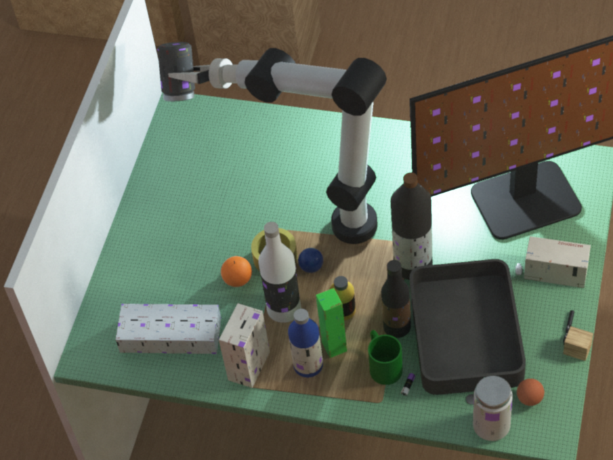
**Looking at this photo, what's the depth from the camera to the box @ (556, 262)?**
About 3.21 m

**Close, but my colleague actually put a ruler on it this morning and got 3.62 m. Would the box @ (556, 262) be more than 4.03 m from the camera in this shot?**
Nope

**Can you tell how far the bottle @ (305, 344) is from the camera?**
About 3.46 m

